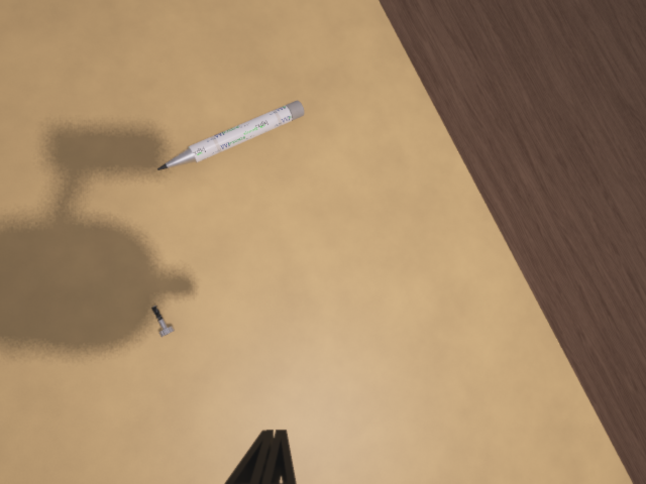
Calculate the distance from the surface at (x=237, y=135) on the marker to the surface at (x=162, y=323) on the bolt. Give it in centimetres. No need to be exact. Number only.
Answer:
18
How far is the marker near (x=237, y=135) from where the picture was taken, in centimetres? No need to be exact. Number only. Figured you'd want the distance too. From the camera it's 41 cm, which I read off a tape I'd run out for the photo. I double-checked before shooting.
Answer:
41
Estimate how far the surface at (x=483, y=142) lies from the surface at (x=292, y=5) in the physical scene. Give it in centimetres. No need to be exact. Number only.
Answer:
118
